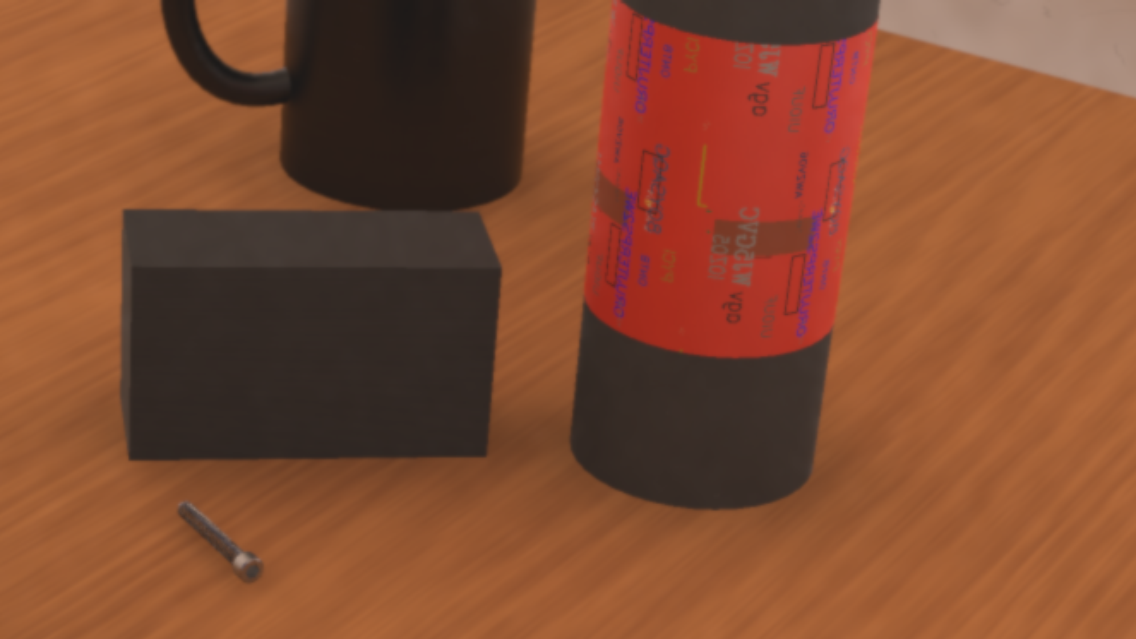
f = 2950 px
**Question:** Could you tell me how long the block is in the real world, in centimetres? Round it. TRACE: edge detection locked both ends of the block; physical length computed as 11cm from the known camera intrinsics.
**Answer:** 11cm

